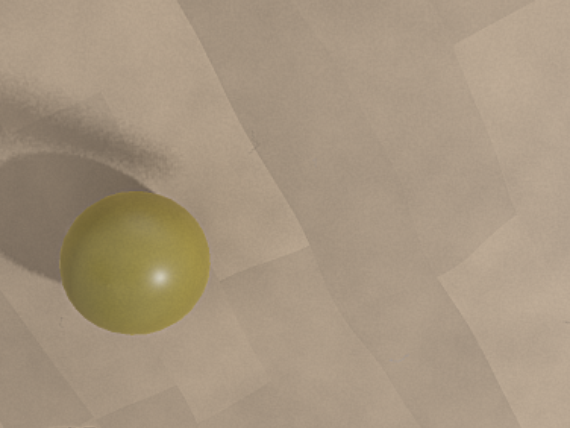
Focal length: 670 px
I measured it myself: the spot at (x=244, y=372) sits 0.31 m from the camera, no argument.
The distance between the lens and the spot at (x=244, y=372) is 0.31 m.
